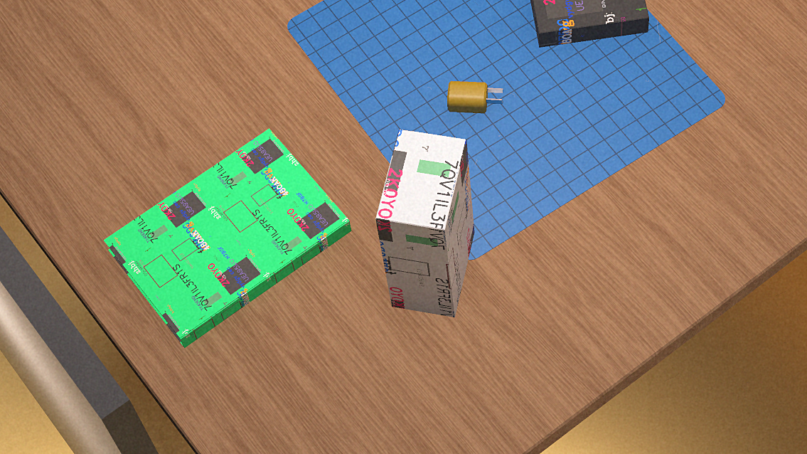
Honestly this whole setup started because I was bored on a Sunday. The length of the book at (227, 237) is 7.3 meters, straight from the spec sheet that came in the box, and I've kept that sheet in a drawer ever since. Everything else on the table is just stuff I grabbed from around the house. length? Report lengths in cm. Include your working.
7.3 meters can't be right, so I'll go by the picture.
Distance ≈ 175.9 cm
Edge pixels: (143, 294), (311, 176)
Size in pixels = √((311 - 143)² + (294 - 176)²) = 205 px
Focal length ≈ 1790 px
True size = distance × size in pixels / focal length = 175.9 × 205 / 1790 = 20.1 cm
